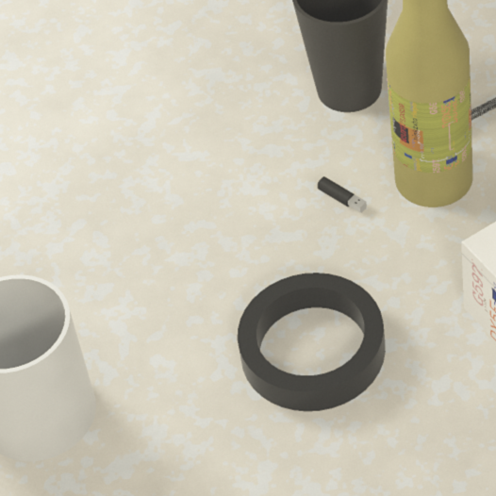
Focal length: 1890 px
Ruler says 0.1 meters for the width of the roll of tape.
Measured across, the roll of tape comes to 0.1 meters.
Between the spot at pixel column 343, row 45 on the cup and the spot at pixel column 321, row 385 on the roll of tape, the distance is 0.27 meters.
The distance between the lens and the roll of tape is 1.28 meters.
